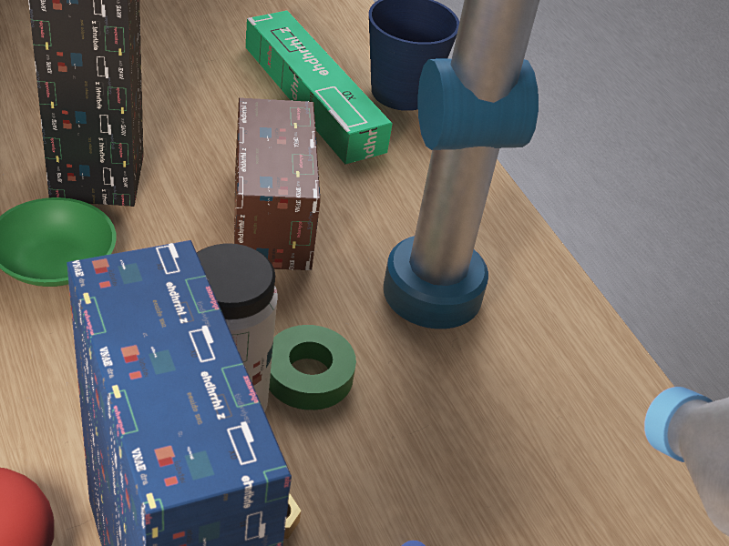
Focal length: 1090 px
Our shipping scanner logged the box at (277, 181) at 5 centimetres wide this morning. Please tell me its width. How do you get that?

True size = 5.0 cm (your figure)
There's nothing to calculate: the width is 5.0 cm.
